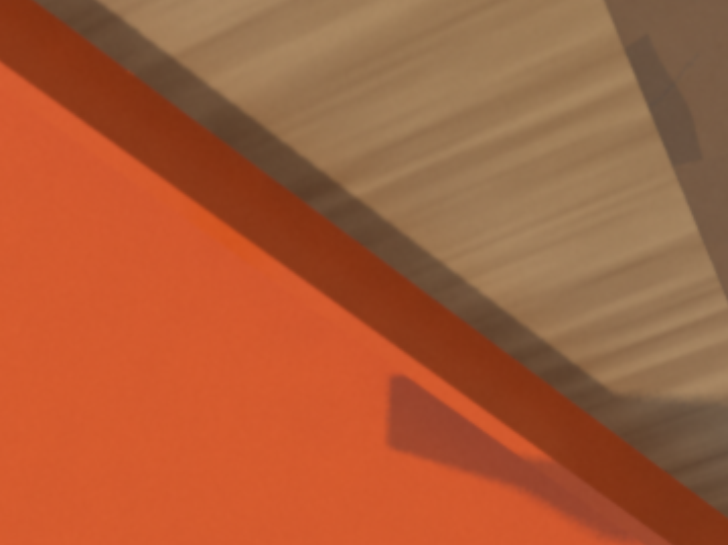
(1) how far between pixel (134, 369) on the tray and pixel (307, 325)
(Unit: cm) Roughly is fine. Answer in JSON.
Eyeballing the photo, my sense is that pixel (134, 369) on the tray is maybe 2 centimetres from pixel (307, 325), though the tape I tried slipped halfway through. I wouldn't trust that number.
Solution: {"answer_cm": 3}
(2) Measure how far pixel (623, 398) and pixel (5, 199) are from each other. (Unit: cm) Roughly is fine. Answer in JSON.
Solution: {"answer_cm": 9}
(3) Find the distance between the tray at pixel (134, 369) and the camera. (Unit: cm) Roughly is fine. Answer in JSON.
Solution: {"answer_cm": 17}
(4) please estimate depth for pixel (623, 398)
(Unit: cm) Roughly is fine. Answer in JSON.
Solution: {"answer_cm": 18}
